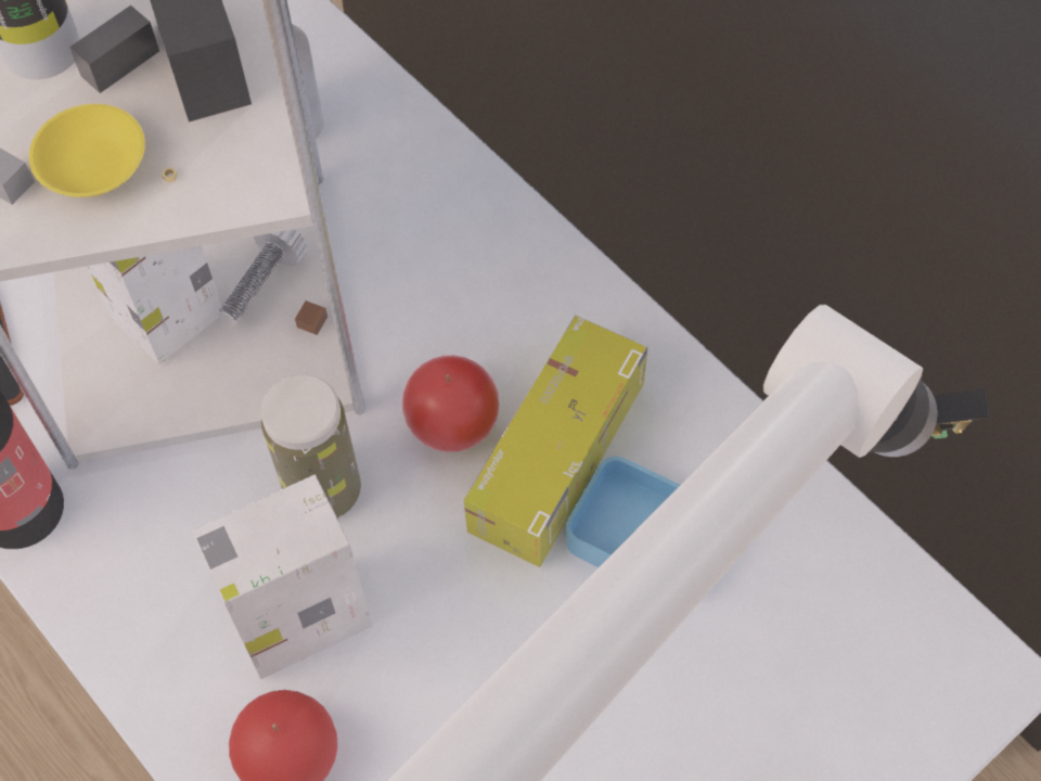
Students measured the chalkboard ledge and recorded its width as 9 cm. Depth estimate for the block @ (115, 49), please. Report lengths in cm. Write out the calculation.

Real size ≈ 6.4 cm
Opposite edges: (80, 73), (150, 23)
Size in the image = √((150 - 80)² + (73 - 23)²) = 86 px
Focal length ≈ 1610 px
Distance from the camera = focal length × real size / size in the image = 1610 × 6.4 / 86 = 119.8 cm
